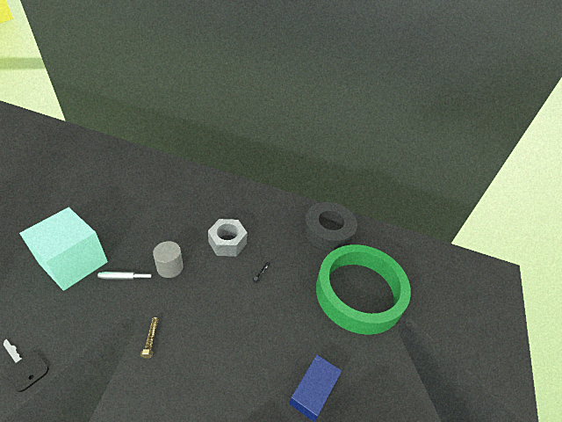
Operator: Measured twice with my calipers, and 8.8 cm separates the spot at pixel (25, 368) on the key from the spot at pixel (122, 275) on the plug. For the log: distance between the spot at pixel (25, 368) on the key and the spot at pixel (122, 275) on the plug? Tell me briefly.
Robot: 8.8 cm, going by the figure you gave.
